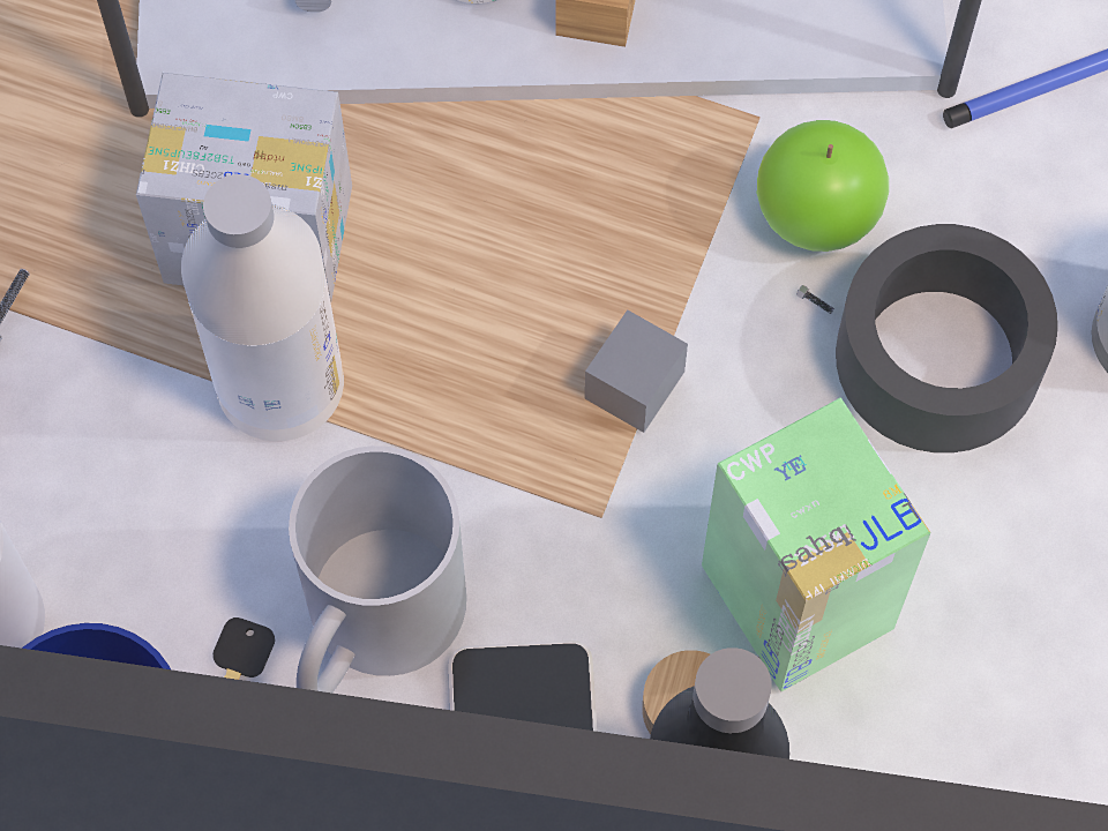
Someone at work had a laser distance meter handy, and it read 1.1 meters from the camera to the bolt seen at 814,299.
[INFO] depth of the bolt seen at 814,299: 1.1 meters.
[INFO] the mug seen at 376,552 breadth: 0.06 meters.
